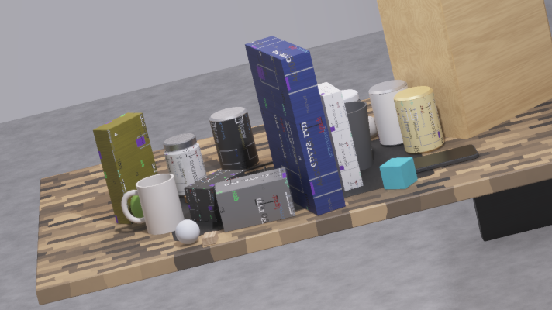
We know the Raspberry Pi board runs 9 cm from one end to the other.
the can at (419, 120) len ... 12 cm.
